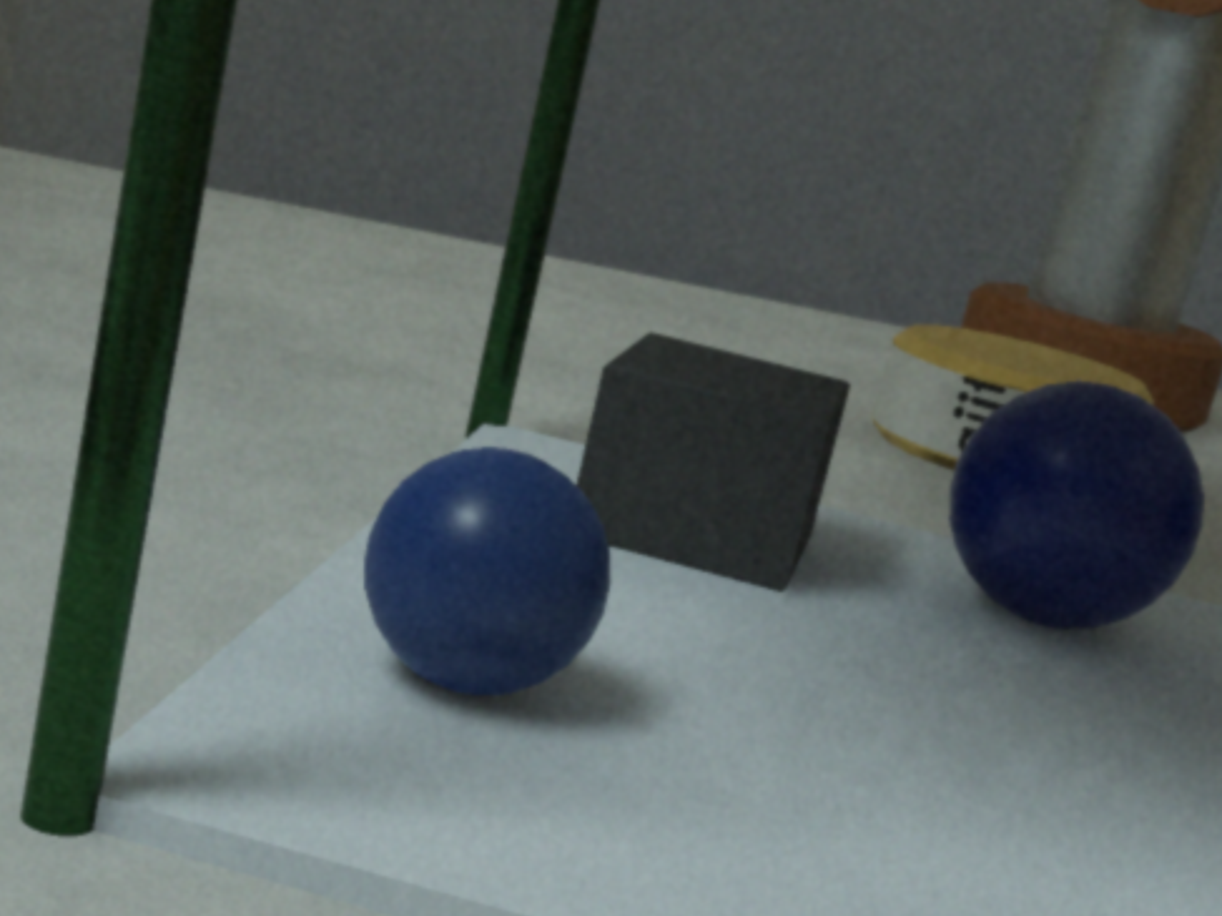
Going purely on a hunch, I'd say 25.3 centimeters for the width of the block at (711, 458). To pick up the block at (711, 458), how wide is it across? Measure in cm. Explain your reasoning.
Depth ≈ 49.9 cm
Opposite edges: (590, 427), (820, 488)
Span in pixels = √((820 - 590)² + (488 - 427)²) = 238 px
Focal length ≈ 2260 px
Physical span = depth × span in pixels / focal length = 49.9 × 238 / 2260 = 5.3 cm
